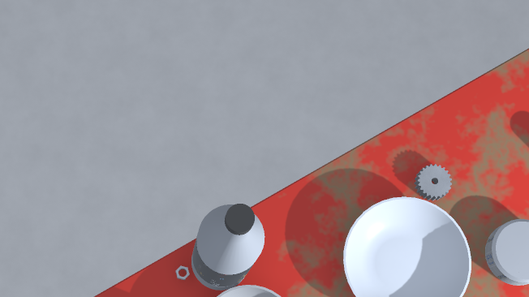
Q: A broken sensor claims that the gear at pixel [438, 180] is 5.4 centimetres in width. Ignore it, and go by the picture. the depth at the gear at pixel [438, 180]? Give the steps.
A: Physical size ≈ 4.8 cm
Endpoints: (419, 192), (447, 171)
Size in the image = √((447 − 419)² + (192 − 171)²) = 35 px
Focal length ≈ 1010 px
Distance from the camera = focal length × physical size ÷ size in the image = 1010 × 4.8 ÷ 35 = 138.5 cm
